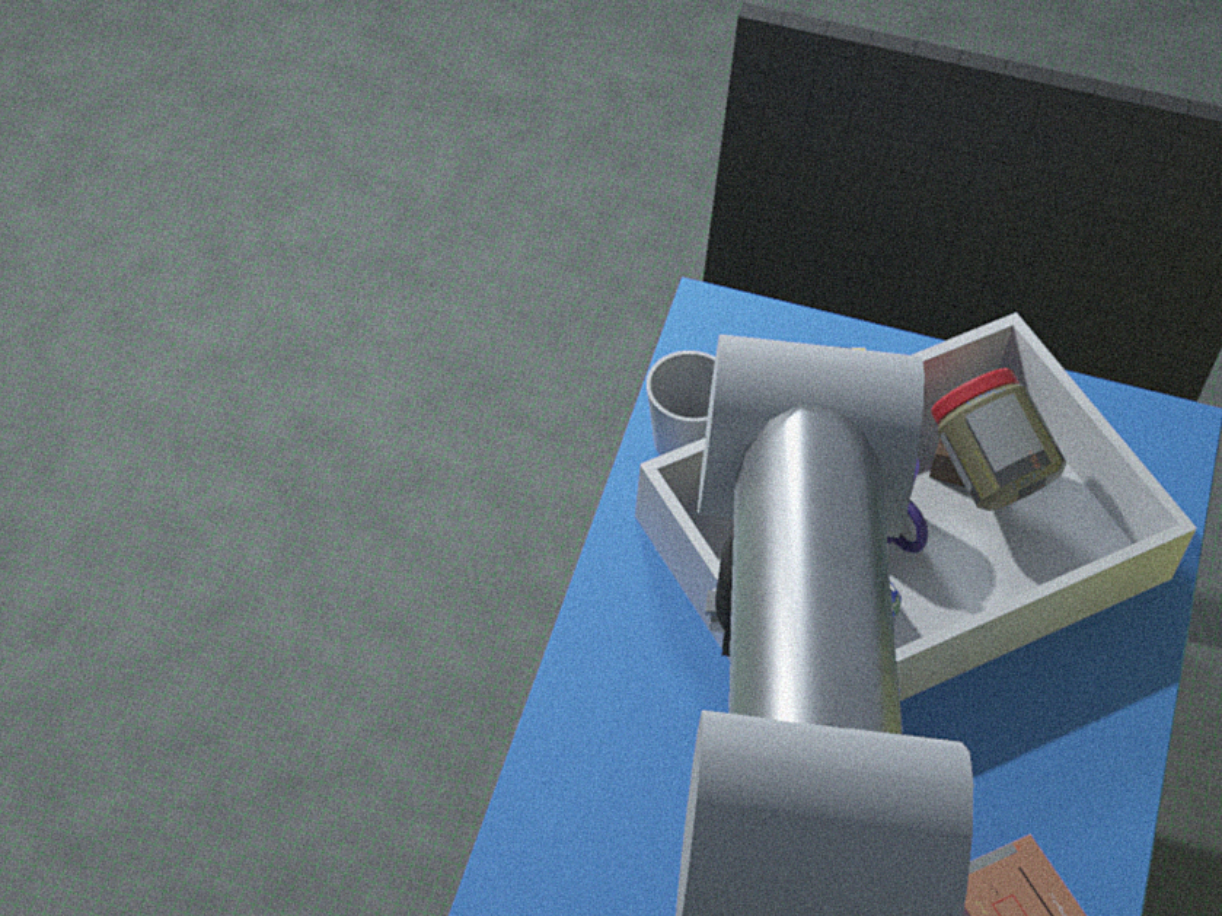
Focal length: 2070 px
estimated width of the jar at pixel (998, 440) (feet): 0.3
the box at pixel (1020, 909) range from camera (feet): 5.1
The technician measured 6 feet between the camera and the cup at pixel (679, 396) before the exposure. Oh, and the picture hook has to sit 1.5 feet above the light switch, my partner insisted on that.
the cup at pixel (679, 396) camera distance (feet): 6
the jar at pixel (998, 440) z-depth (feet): 5.6
